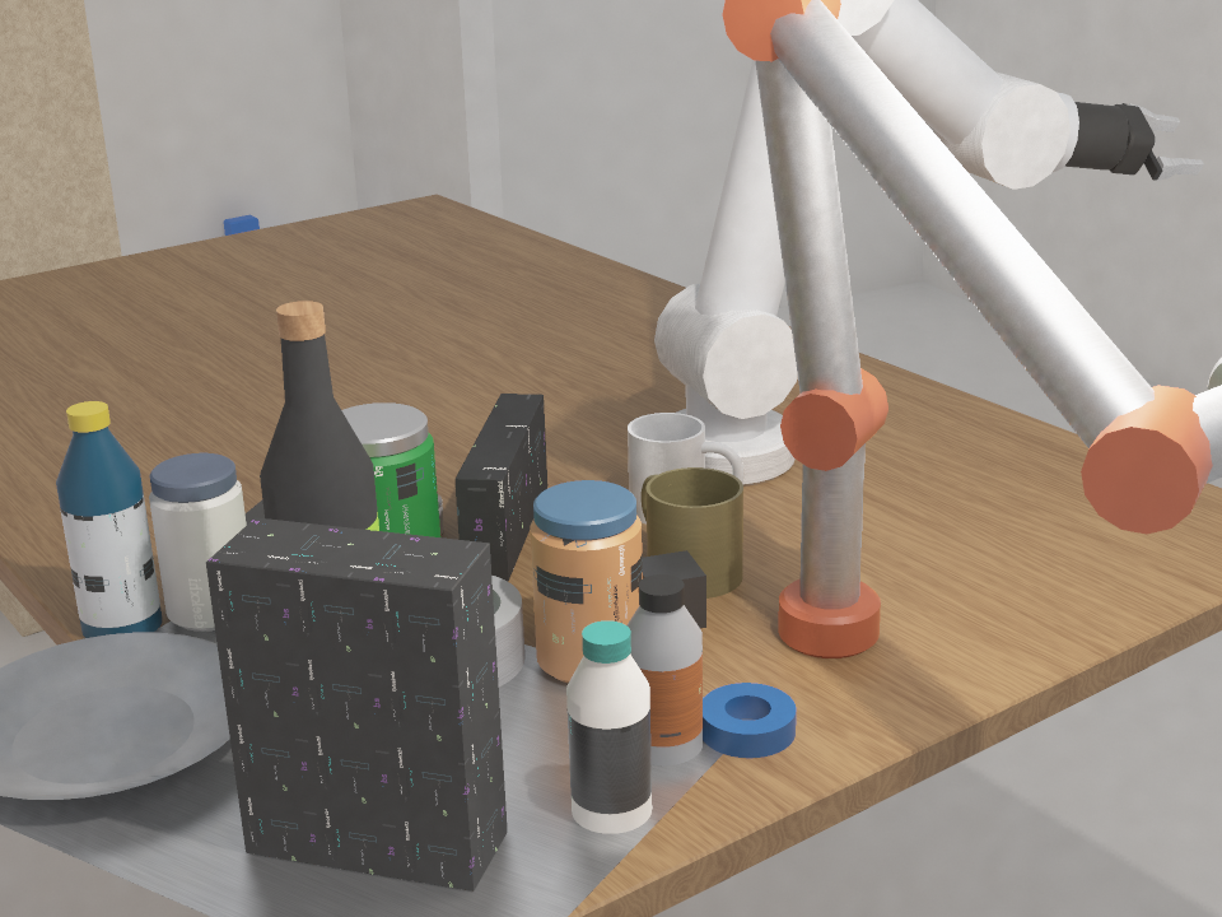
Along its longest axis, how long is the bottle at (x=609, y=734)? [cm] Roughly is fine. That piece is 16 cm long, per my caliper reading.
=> 16 cm
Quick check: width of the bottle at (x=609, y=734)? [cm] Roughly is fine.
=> 6 cm
